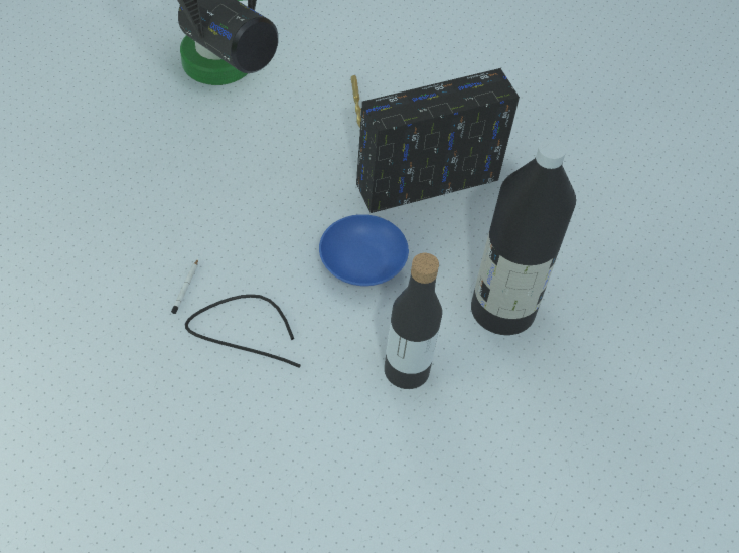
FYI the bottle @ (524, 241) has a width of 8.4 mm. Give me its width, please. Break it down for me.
8.4 mm can't be right, so I'll go by the picture.
Distance ≈ 116.0 cm
Opposite edges: (491, 224), (558, 248)
Apparent span = √((558 - 491)² + (248 - 224)²) = 71 px
Focal length ≈ 970 px
True span = distance × apparent span / focal length = 116.0 × 71 / 970 = 8.5 cm
